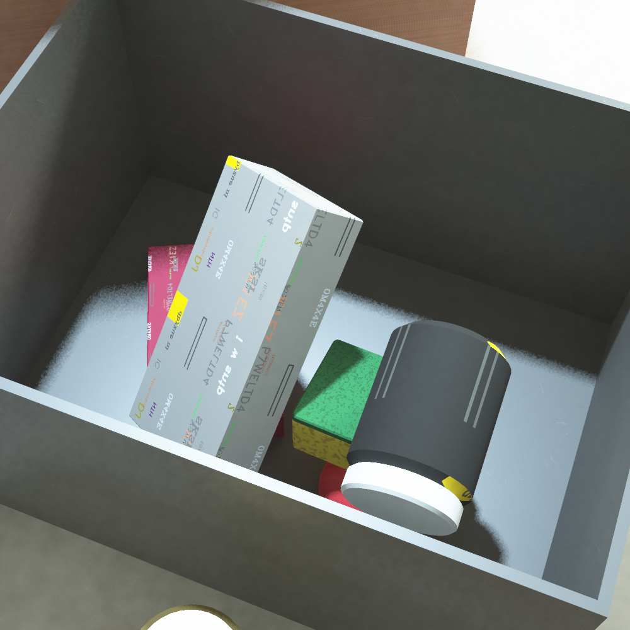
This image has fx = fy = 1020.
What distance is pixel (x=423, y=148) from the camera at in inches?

27.1 in

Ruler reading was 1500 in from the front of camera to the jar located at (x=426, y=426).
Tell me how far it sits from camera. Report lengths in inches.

Roughly 21.1 in. The 1500 in figure must have the wrong number or unit.

